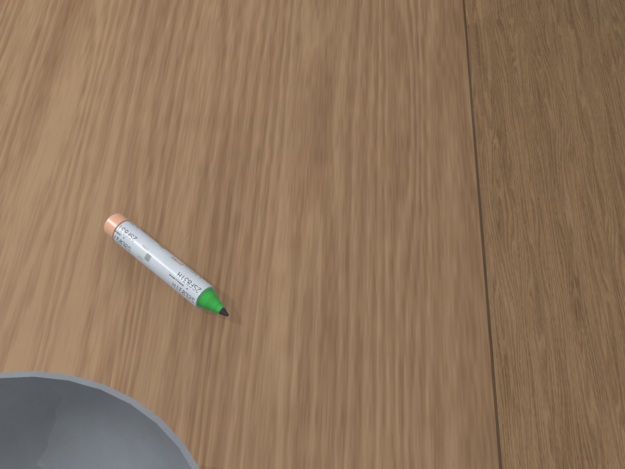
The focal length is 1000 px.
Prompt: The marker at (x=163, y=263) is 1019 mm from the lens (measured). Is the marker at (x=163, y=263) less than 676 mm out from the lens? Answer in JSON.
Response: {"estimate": false}

